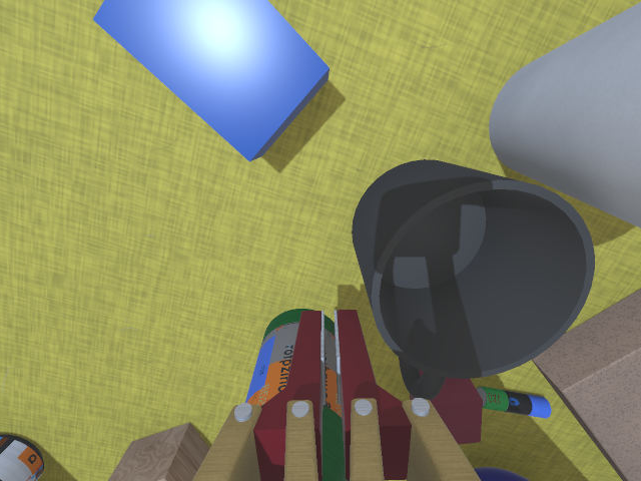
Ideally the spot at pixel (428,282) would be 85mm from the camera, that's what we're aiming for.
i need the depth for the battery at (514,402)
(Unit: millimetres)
212mm
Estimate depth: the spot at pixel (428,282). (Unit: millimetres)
190mm
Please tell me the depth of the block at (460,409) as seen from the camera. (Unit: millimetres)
184mm
